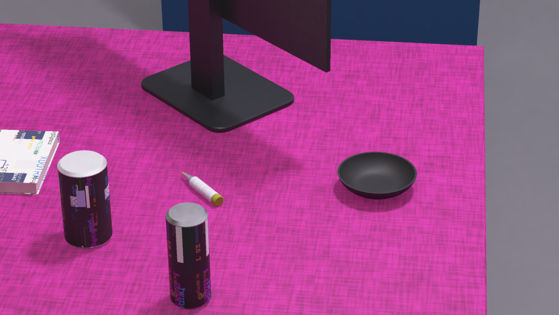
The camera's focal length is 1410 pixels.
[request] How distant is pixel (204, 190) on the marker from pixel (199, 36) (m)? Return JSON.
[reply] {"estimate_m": 0.31}
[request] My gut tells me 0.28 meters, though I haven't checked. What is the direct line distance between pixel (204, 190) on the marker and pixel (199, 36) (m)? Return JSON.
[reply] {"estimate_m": 0.31}
